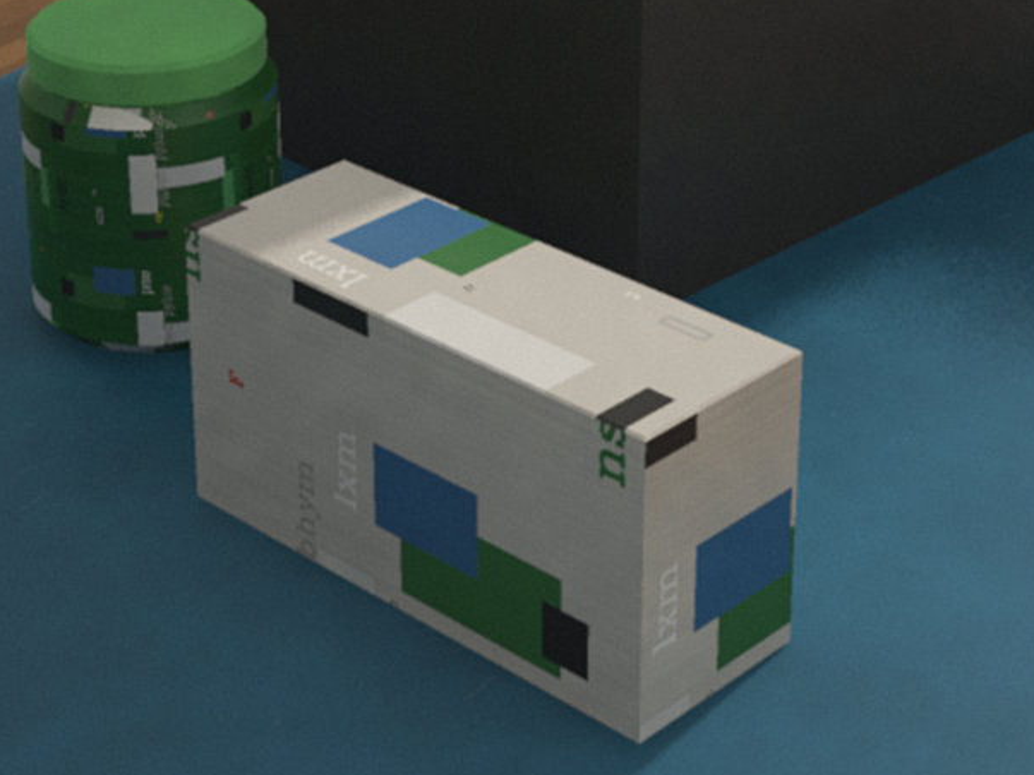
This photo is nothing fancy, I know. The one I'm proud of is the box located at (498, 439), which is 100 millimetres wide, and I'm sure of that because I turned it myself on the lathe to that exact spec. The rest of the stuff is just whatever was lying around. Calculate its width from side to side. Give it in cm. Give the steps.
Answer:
Physical size = 10.0 cm (your figure)
No estimate is needed, so the answer is 10.0 cm.
